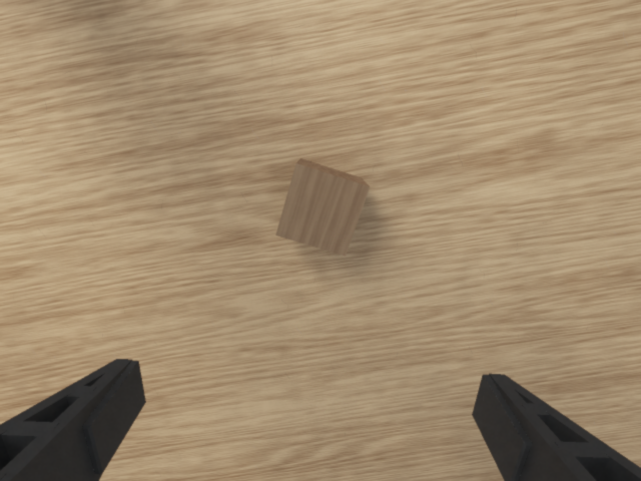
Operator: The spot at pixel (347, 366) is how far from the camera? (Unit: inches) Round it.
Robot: 12 in
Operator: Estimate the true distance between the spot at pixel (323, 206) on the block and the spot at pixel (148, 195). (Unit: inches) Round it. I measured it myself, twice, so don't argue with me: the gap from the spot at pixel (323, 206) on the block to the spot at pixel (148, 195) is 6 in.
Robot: 6 in
